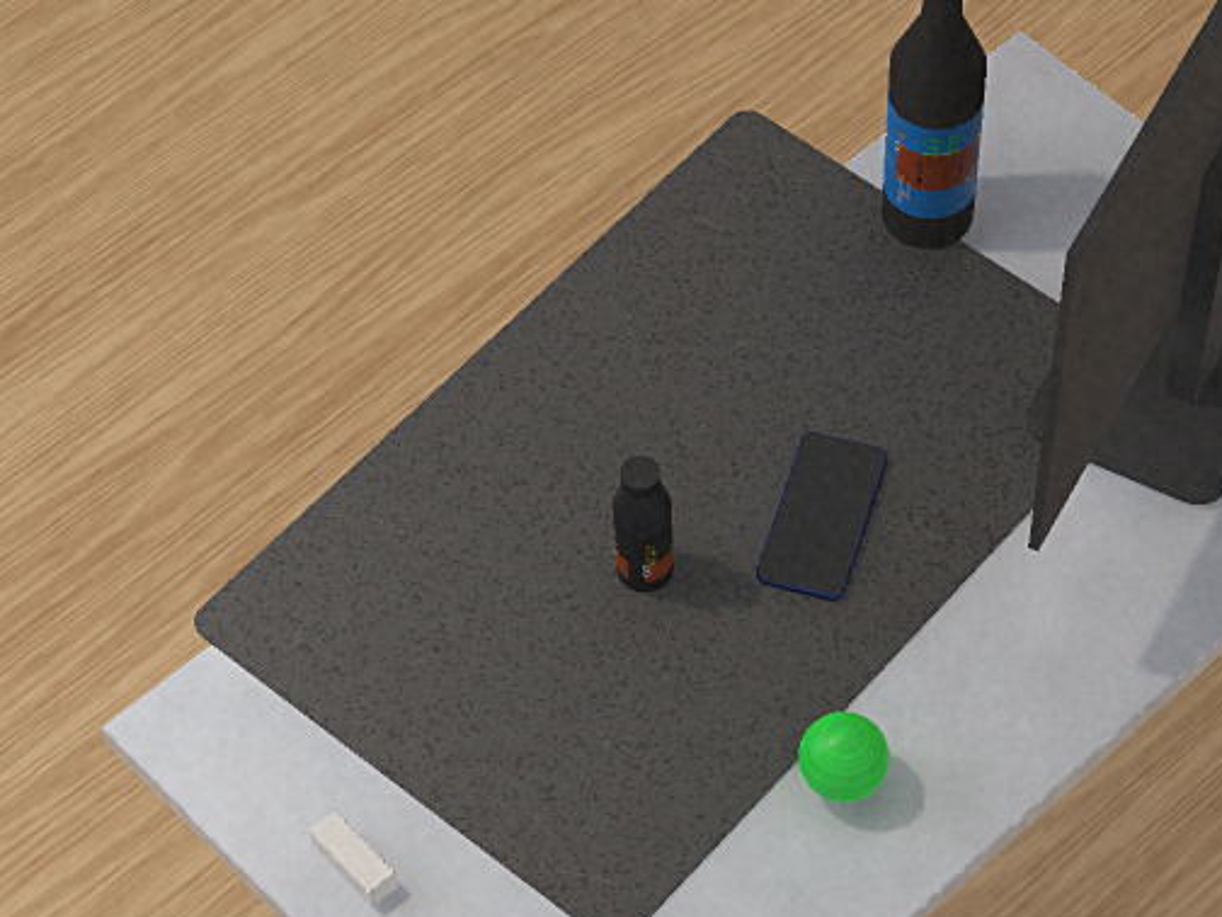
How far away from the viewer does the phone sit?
256 cm
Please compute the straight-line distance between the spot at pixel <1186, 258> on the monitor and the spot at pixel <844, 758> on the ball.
46 cm
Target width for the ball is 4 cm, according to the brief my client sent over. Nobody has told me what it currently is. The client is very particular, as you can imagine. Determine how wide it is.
6 cm
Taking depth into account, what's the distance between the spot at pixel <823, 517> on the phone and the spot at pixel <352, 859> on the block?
46 cm
